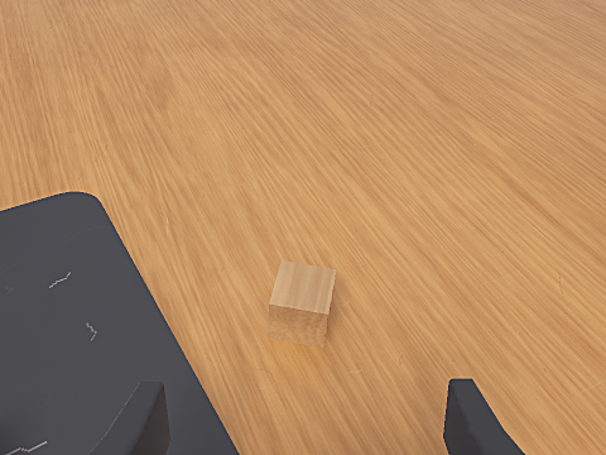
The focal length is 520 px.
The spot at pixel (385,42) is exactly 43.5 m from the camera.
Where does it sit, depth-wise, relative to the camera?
That 43.5 m doesn't fit this picture. I'd estimate 43.5 cm.
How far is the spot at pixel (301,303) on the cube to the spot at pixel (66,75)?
I'd say 26.3 cm.
